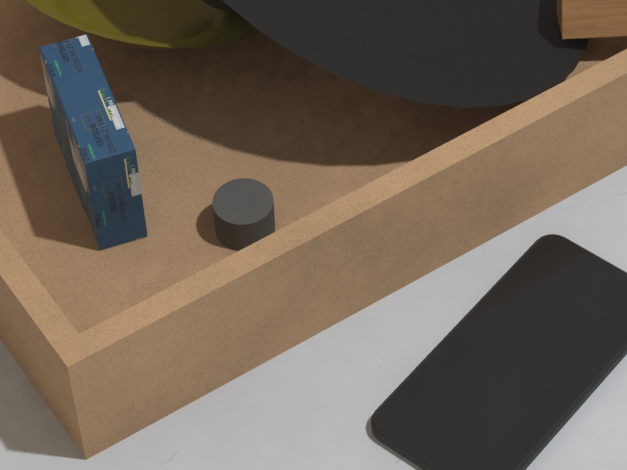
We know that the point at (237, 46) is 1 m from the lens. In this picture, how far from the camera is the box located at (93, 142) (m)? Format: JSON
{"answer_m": 0.885}
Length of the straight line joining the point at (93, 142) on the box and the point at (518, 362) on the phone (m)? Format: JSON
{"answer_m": 0.199}
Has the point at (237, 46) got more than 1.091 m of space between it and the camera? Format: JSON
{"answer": false}
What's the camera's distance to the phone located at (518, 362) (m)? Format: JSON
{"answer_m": 0.872}
